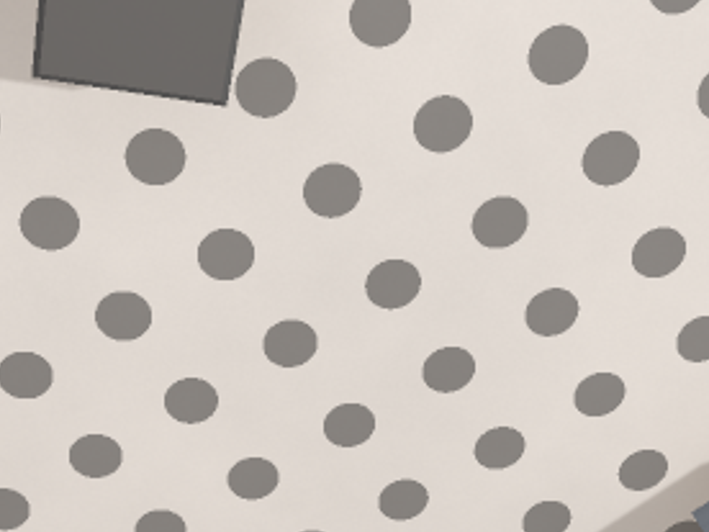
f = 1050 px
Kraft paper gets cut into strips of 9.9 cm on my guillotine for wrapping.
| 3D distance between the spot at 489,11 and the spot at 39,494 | 12.9 cm |
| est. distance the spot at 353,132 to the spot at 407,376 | 5.3 cm |
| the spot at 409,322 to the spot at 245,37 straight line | 6.5 cm |
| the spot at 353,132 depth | 18.7 cm |
